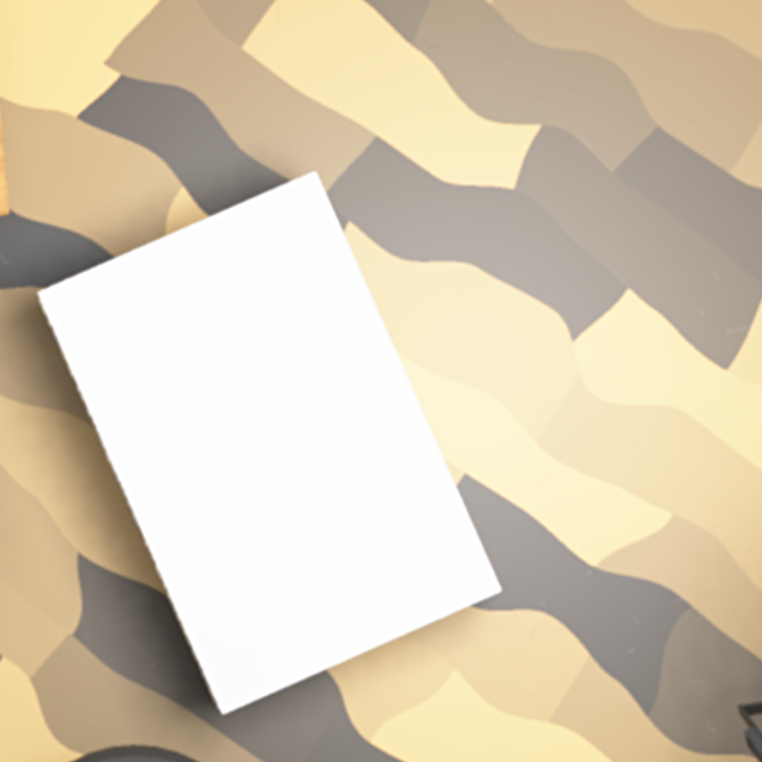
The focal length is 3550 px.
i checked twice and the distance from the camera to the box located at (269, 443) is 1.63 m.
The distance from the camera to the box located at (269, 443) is 1.63 m.
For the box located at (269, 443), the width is 0.14 m.
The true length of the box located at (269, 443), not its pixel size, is 0.21 m.
